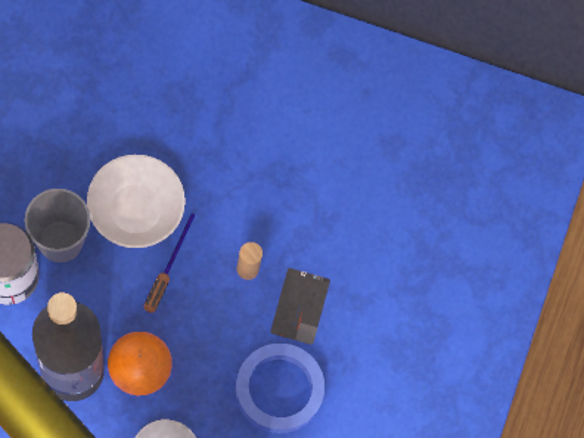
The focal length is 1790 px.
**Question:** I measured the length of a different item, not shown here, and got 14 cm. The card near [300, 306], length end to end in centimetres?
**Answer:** 8 cm.

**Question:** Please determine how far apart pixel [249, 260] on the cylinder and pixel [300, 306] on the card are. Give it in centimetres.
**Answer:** 10 cm.

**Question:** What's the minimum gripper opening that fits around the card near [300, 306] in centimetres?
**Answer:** 5 cm.

